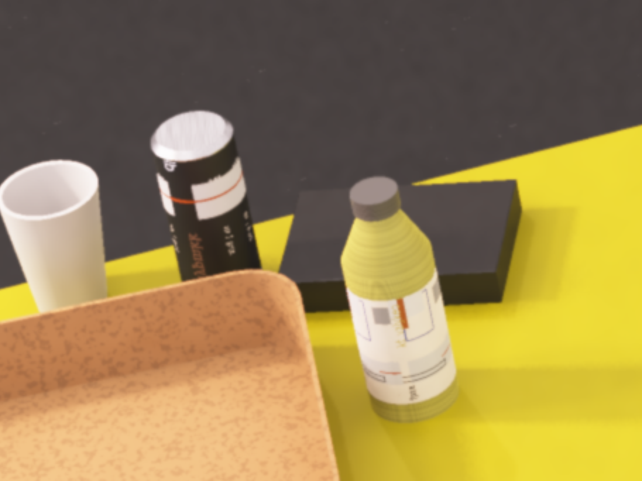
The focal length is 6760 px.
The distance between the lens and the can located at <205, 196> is 431 cm.
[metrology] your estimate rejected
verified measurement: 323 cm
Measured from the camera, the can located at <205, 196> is 323 cm away.
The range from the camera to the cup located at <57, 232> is 326 cm.
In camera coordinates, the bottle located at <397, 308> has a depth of 314 cm.
